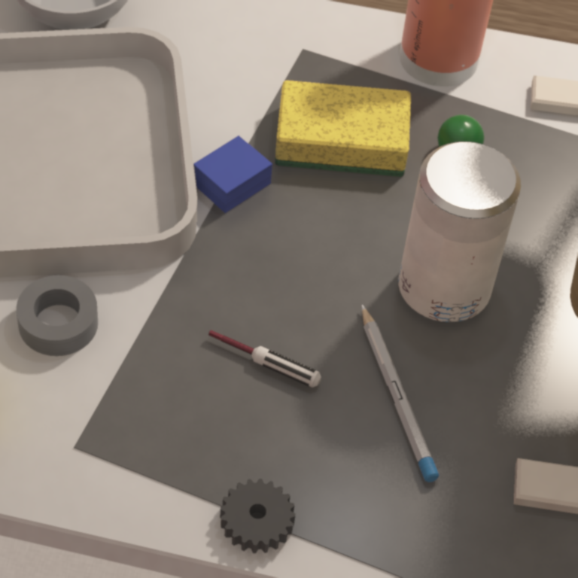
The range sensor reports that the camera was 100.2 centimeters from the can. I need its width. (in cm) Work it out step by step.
Depth ≈ 100.2 cm (from the question)
Endpoints: (410, 220), (505, 244)
Apparent size = √((505 − 410)² + (244 − 220)²) = 98 px
Focal length ≈ 1500 px
Real size = depth × apparent size / focal length = 100.2 × 98 / 1500 = 6.5 cm
